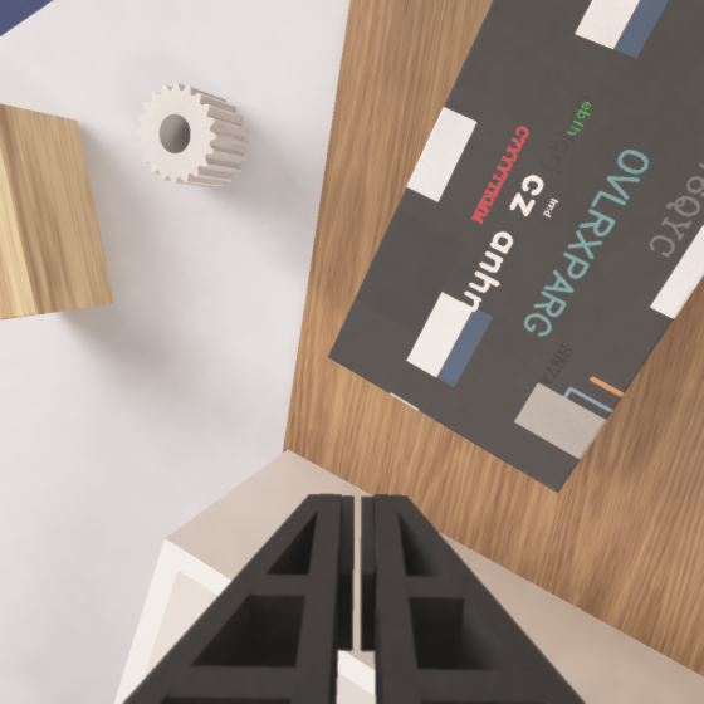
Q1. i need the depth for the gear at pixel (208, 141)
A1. About 216 mm

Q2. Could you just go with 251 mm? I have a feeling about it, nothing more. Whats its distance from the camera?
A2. About 216 mm

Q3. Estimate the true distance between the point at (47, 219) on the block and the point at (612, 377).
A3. About 217 mm

